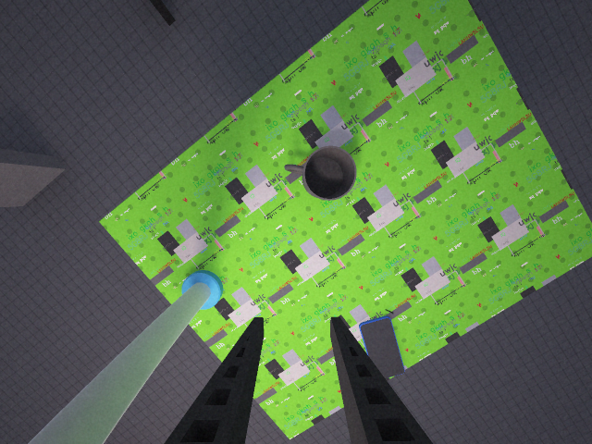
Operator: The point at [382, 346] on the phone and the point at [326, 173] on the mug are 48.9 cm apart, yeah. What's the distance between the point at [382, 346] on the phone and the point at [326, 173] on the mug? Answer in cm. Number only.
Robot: 48.9
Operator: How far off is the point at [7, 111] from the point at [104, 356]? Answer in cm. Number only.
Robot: 164.7
